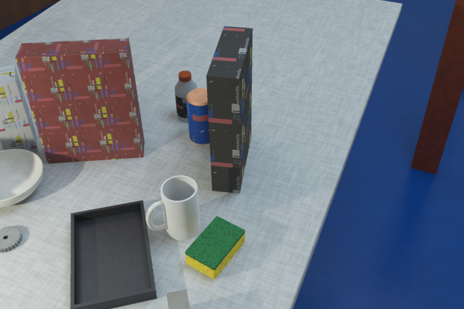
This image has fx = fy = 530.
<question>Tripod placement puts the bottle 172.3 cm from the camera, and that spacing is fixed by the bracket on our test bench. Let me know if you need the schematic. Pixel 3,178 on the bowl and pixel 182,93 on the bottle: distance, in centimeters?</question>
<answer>It comes to 59.5 cm.</answer>
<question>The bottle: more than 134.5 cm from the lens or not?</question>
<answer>Yes.</answer>
